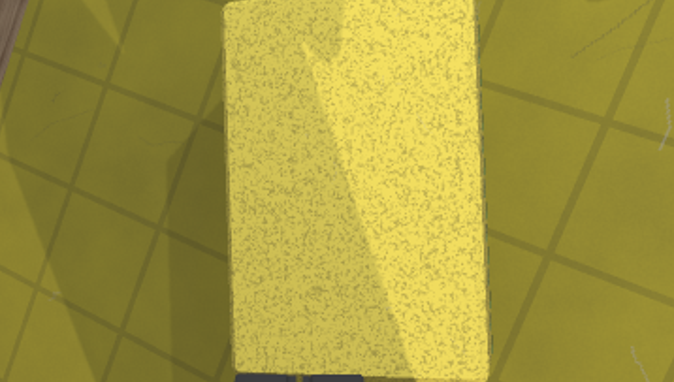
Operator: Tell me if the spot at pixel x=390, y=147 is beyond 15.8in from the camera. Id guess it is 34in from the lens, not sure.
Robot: no
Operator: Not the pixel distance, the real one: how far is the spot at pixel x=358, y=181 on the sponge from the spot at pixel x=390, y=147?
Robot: roughly 0.5in
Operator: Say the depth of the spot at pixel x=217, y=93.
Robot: roughly 8.9in
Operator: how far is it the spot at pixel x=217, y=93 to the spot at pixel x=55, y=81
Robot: roughly 2.8in
